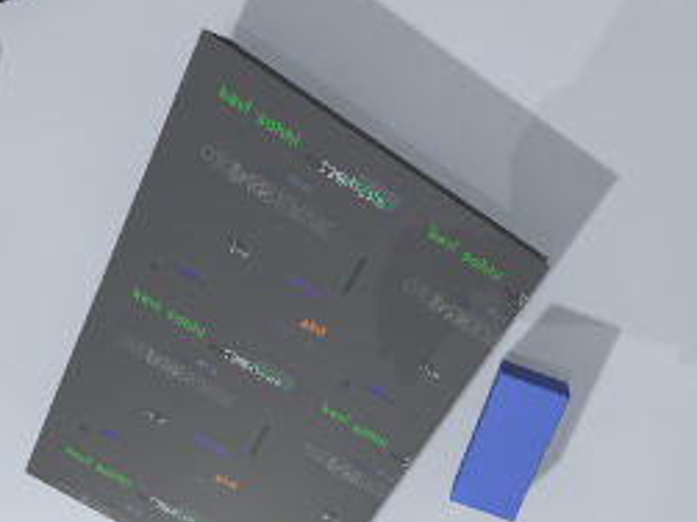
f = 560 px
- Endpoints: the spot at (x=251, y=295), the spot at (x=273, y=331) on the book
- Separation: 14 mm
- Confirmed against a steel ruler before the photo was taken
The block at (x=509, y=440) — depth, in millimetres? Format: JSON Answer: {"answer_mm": 188}
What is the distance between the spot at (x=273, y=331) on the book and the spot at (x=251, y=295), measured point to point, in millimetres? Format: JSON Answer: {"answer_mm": 14}
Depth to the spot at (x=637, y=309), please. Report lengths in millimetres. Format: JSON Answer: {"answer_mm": 180}
